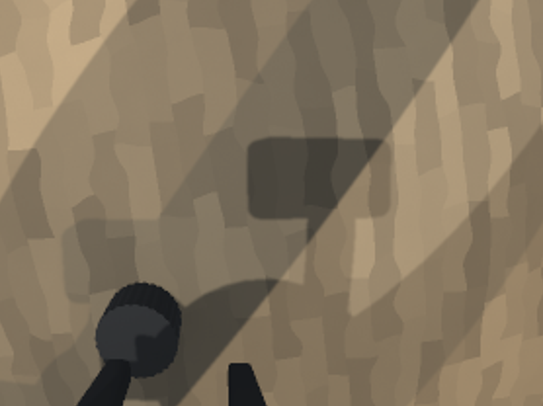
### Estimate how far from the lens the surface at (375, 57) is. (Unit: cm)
About 15.2 cm.

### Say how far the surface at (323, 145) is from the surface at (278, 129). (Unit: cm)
About 1.6 cm.

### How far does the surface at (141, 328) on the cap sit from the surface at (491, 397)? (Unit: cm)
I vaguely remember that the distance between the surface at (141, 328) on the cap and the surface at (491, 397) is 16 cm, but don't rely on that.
About 15.9 cm.

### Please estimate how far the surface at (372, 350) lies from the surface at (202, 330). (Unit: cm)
About 6.6 cm.

